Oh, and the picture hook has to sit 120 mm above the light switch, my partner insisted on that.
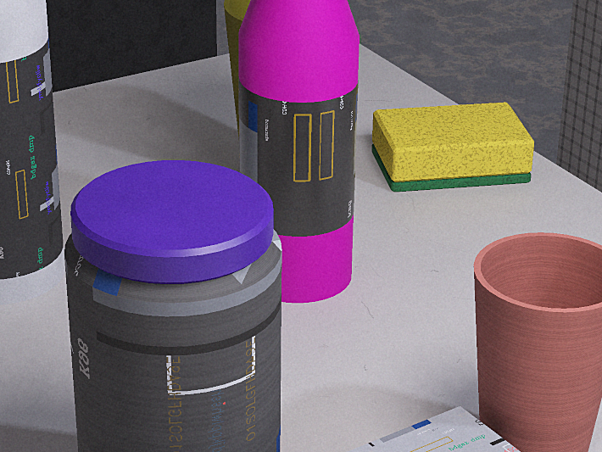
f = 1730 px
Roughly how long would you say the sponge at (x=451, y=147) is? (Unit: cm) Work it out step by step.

Depth ≈ 103.8 cm
Edge pixels: (371, 151), (533, 142)
Span in the image = sqrt((533 - 371)^2 + (151 - 142)^2) = 162 px
True span = depth * span in the image / focal length = 103.8 * 162 / 1730 = 9.7 cm
